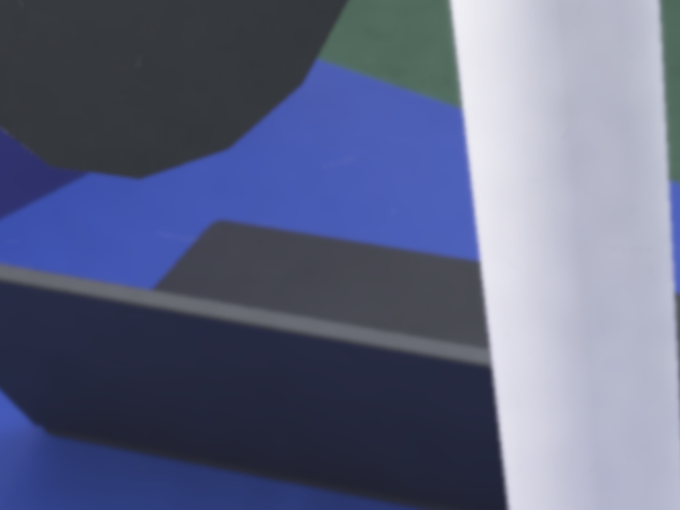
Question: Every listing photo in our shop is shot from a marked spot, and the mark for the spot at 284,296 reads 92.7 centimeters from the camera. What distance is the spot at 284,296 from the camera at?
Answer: 92.7 centimeters.

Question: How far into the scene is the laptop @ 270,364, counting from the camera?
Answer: 71 centimeters.

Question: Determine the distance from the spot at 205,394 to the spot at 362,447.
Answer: 5.8 centimeters.

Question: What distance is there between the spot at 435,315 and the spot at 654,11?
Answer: 45 centimeters.

